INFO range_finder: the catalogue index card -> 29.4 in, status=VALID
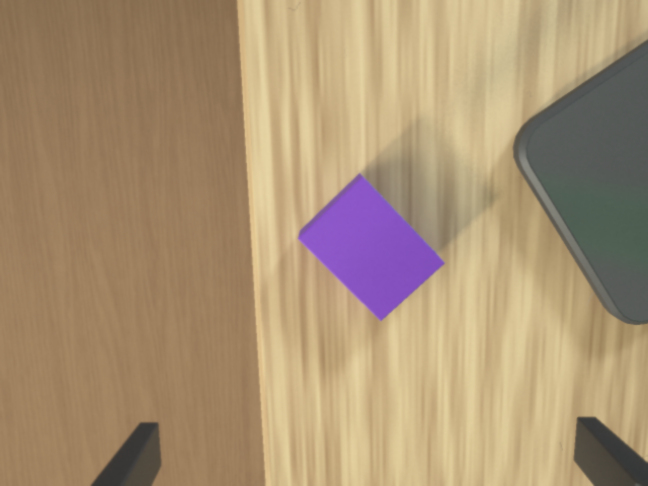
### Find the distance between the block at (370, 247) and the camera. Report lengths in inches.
about 6.3 in

